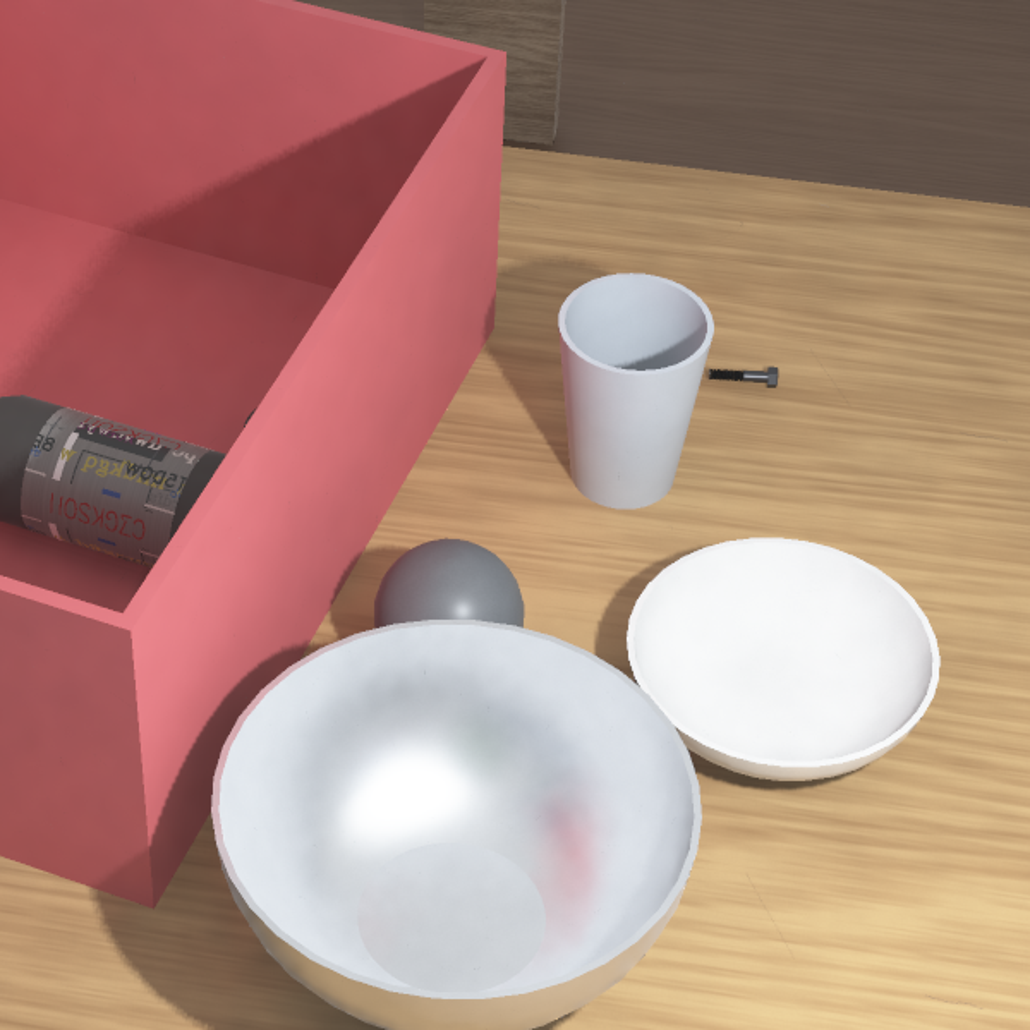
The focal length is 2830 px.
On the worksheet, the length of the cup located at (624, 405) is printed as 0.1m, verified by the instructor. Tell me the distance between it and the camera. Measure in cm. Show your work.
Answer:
True size ≈ 10.0 cm (as stated)
Edges: (589, 498), (649, 276)
Size in the image = √((649 − 589)² + (498 − 276)²) = 230 px
Distance from the camera = focal length × true size ÷ size in the image = 2830 × 10.0 ÷ 230 = 123.0 cm
